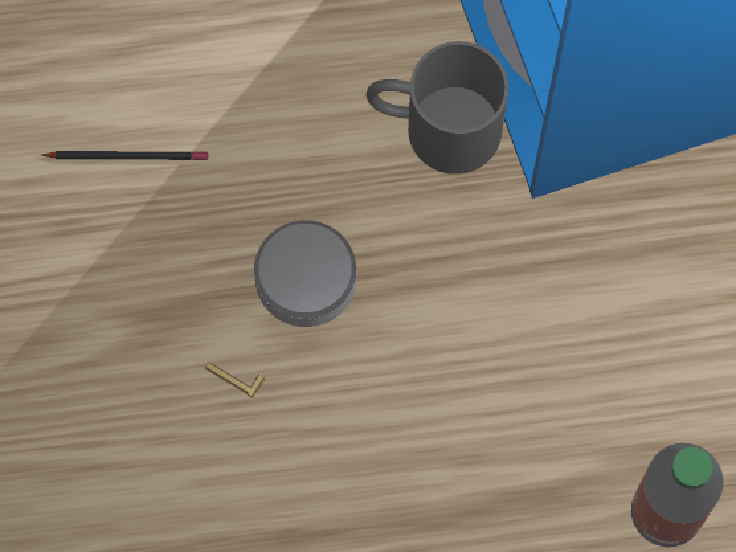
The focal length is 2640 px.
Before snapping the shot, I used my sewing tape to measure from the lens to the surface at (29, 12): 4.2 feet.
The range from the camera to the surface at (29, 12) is 4.2 feet.
